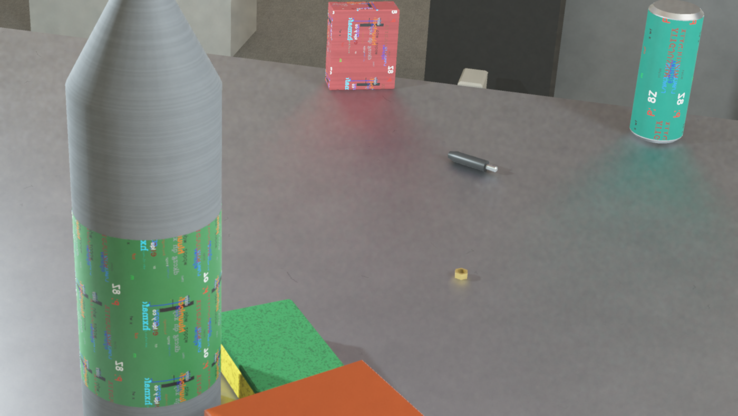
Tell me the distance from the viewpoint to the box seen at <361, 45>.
It's about 1.351 m away.
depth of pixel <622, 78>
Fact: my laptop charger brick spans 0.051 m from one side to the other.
The depth is 3.371 m.
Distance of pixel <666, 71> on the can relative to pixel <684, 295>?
0.308 m or so.
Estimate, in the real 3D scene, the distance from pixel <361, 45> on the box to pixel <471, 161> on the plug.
About 0.217 m.
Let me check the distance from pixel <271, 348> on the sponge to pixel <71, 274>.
It's about 0.213 m.
